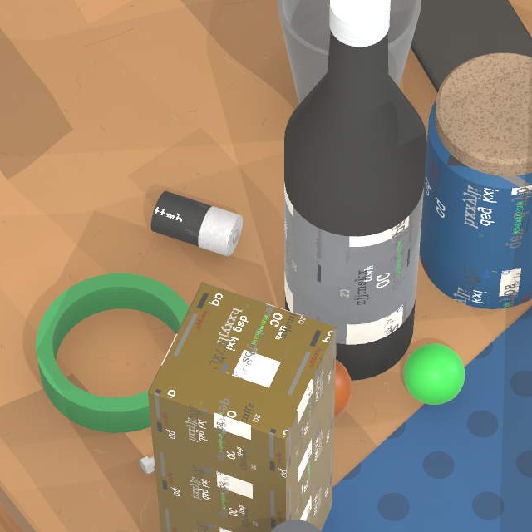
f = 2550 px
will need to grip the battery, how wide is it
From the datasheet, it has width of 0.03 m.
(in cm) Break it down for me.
Actual span ≈ 3.0 cm (your figure)
So the width is 3.0 cm.
